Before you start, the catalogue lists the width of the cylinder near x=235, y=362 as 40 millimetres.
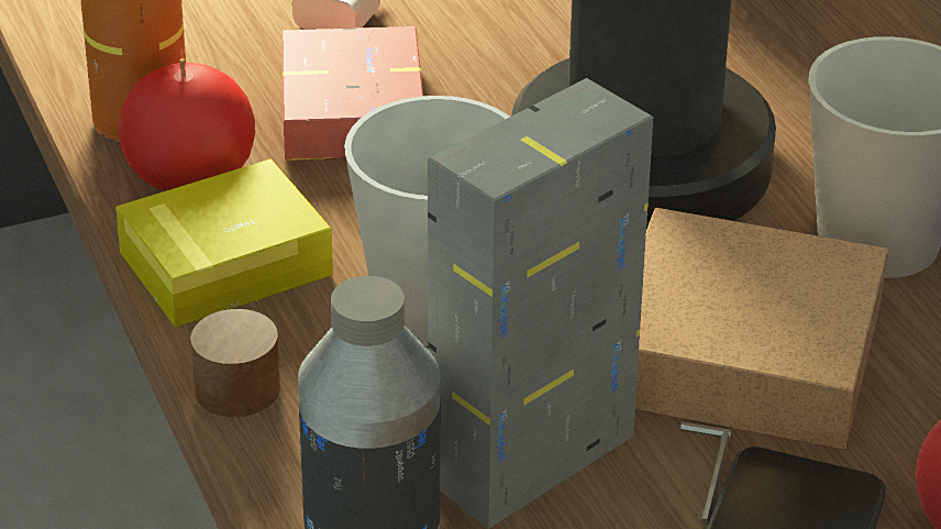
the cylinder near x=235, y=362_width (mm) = 40
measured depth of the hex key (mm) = 1096
